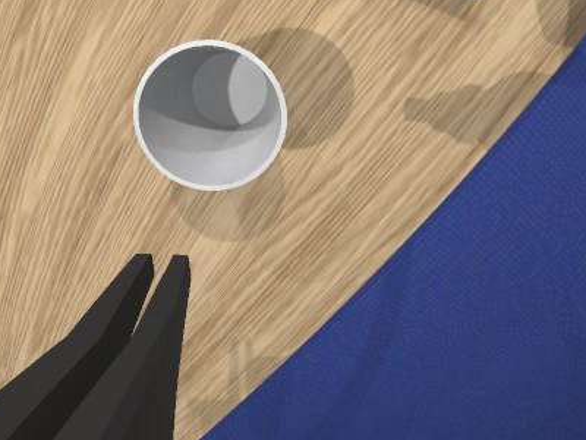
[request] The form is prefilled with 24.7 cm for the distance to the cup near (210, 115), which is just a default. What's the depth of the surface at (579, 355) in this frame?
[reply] 177.9 cm
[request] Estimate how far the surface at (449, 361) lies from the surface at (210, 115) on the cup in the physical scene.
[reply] 178.1 cm
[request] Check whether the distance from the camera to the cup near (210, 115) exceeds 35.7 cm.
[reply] No
